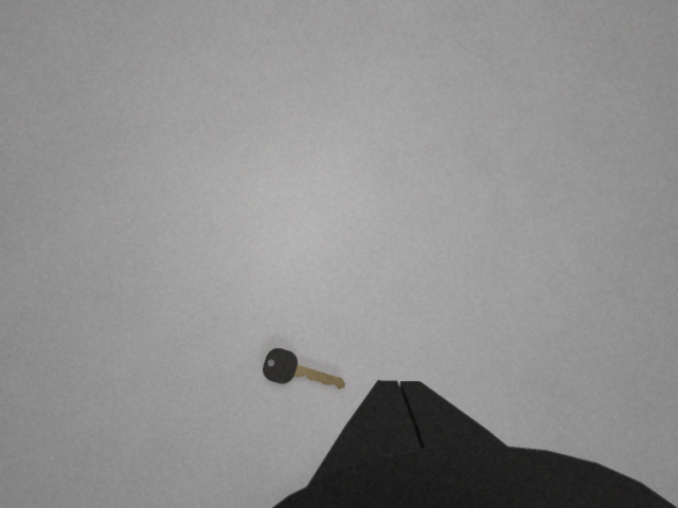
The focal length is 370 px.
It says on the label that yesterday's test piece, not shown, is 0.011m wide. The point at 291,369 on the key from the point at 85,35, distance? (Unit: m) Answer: approx. 0.277m
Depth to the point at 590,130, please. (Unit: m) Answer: approx. 0.305m
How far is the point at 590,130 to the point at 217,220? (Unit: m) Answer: approx. 0.303m
